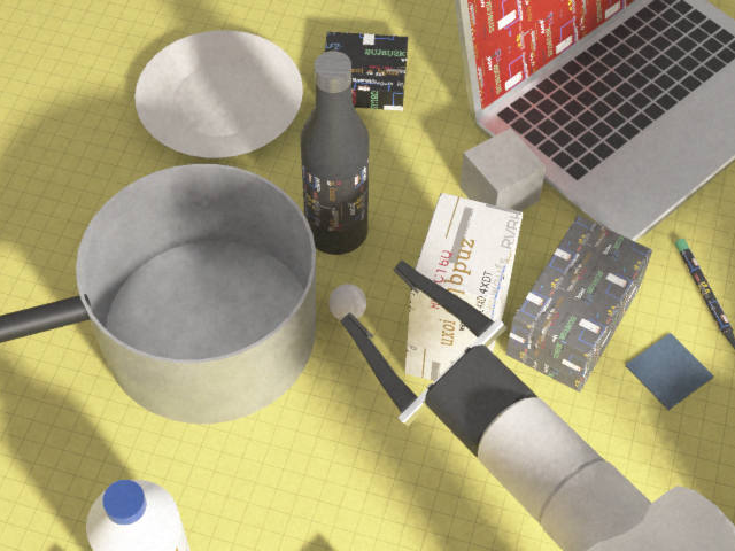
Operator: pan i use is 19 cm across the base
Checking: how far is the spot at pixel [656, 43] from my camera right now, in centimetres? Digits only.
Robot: 133.5
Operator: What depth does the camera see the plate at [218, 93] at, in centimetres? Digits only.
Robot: 130.5
